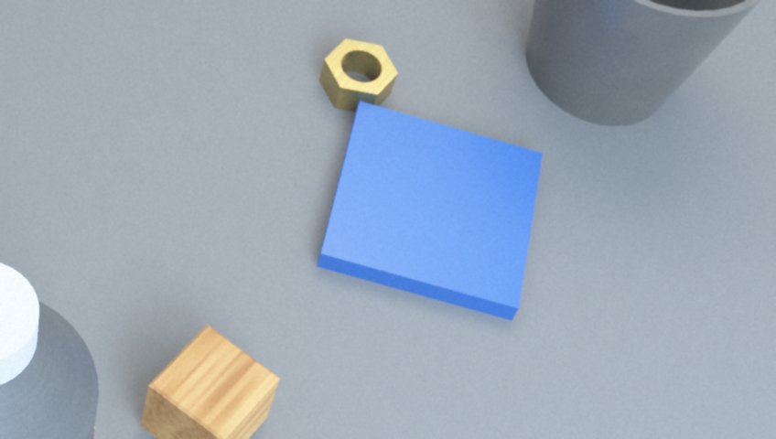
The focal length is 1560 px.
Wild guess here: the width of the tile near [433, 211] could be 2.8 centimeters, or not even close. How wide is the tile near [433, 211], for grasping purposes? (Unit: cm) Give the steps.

Distance: about 59.3 cm
Opposite edges: (338, 183), (529, 236)
Size in pixels = sqrt((529 - 338)^2 + (236 - 183)^2) = 198 px
Physical size = distance * size in pixels / focal length = 59.3 * 198 / 1560 = 7.5 cm
